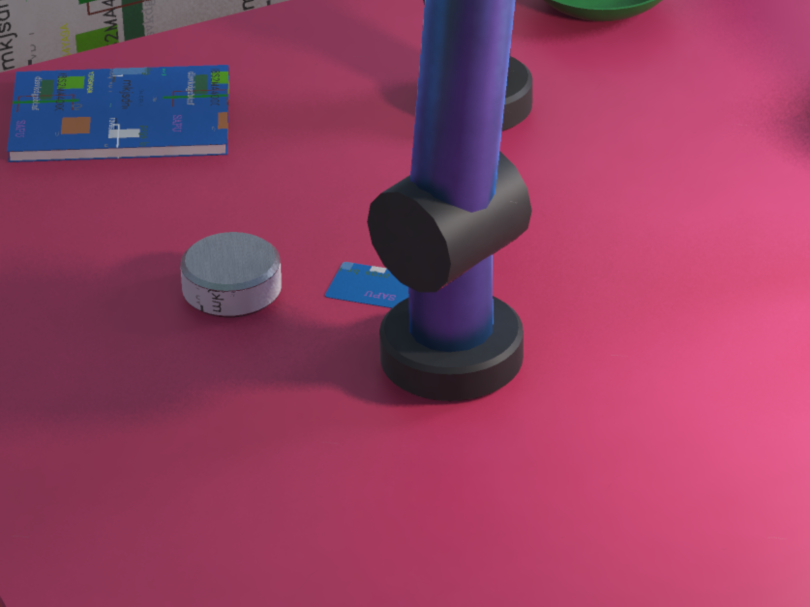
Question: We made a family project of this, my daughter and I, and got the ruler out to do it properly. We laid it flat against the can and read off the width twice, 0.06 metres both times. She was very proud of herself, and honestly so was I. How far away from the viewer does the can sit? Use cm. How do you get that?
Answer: Actual size = 6.0 cm (your figure)
Opposite edges: (181, 274), (280, 274)
Apparent size = 280 - 181 = 99 px
Focal length ≈ 3380 px
Depth = focal length * actual size / apparent size = 3380 * 6.0 / 99 = 204.8 cm
